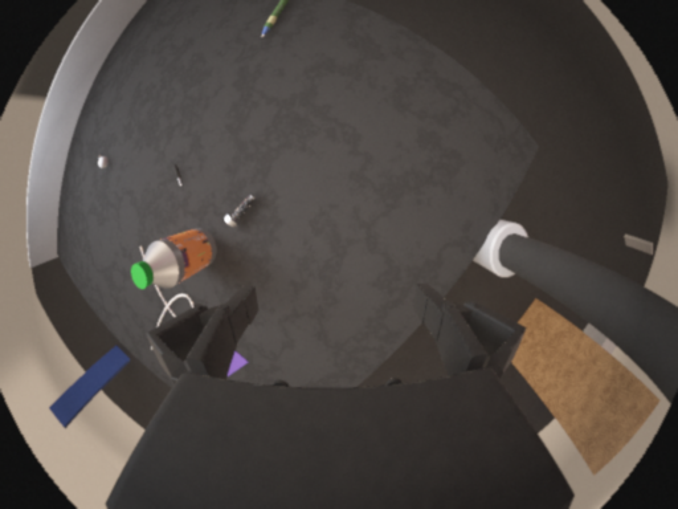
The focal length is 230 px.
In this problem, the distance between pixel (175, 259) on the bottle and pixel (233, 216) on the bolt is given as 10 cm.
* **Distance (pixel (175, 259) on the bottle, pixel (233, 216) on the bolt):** 10 cm
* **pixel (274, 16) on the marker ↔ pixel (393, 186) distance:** 34.1 cm
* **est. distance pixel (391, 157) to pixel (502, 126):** 20.3 cm
